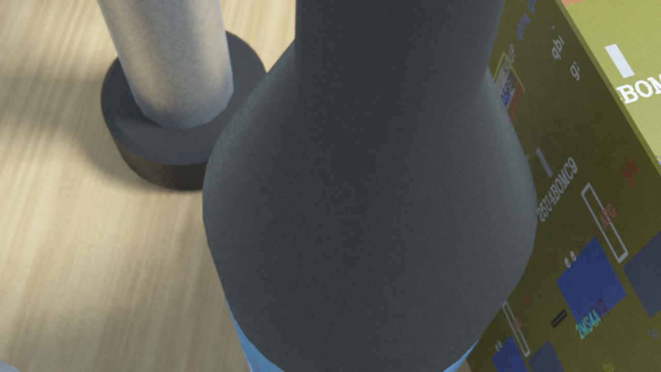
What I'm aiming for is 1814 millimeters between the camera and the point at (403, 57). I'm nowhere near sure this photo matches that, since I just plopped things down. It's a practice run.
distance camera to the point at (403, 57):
104 millimeters
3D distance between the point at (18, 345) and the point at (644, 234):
279 millimeters
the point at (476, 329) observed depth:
166 millimeters
